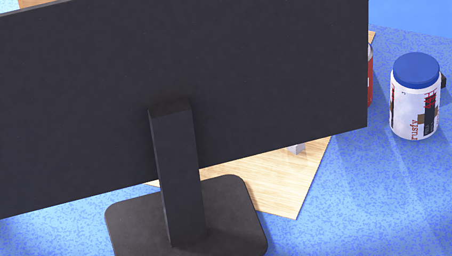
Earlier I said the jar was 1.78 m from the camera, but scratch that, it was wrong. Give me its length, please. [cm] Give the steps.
Distance from the camera ≈ 201.8 cm
Endpoints: (413, 140), (417, 52)
Apparent size = sqrt((417 - 413)^2 + (140 - 52)^2) = 88 px
Focal length ≈ 1310 px
True size = distance from the camera * apparent size / focal length = 201.8 * 88 / 1310 = 13.6 cm
